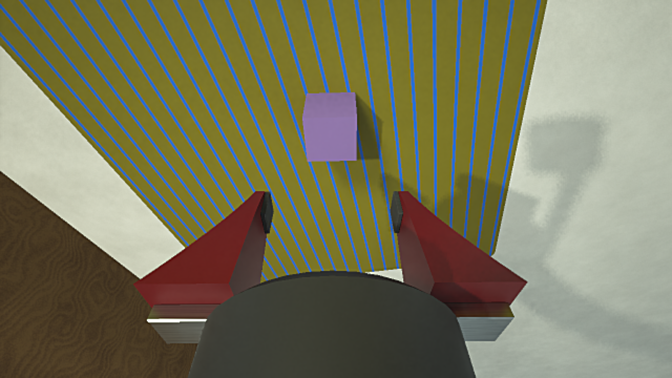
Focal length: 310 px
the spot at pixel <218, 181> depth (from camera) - 31.2 cm
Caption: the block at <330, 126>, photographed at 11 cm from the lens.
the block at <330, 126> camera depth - 11 cm
